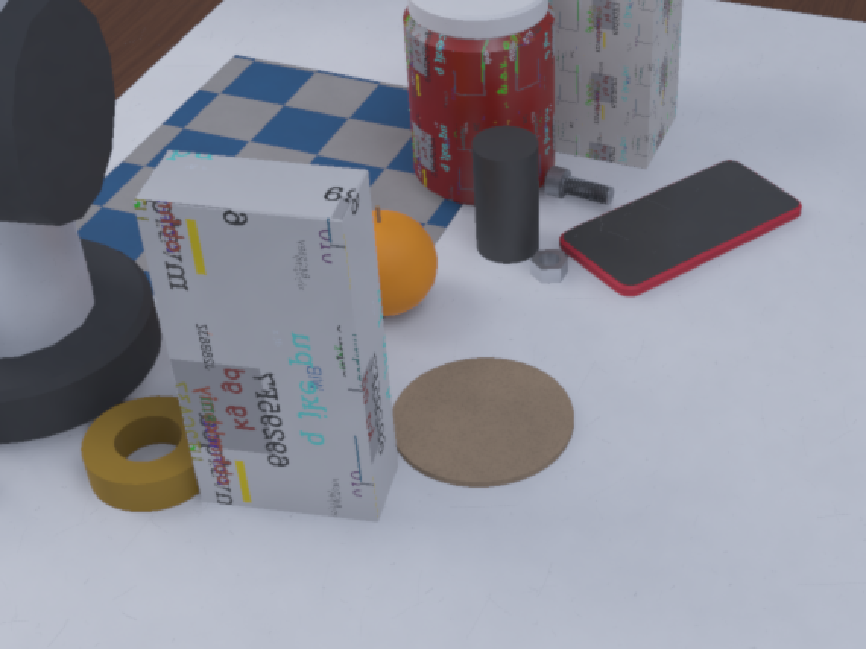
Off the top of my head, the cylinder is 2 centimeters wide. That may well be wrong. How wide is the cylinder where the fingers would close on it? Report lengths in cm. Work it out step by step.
Distance from the camera ~ 82.4 cm
Edges: (474, 195), (538, 195)
Span in pixels = 538 - 474 = 64 px
Focal length ~ 1440 px
Actual span = distance from the camera * span in pixels / focal length = 82.4 * 64 / 1440 = 3.7 cm
